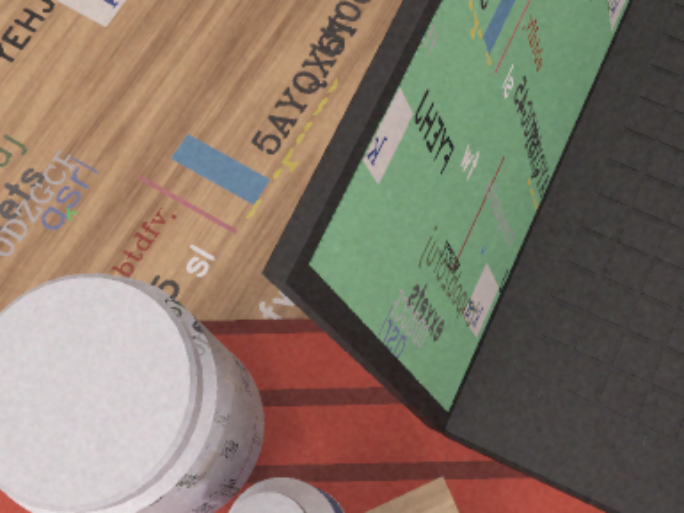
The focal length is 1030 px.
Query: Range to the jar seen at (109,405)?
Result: 358 millimetres
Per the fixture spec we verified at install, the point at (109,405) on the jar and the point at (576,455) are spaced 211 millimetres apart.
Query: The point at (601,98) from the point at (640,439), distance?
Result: 162 millimetres
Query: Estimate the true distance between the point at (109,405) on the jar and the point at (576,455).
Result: 211 millimetres
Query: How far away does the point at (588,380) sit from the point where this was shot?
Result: 459 millimetres
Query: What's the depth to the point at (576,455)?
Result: 453 millimetres
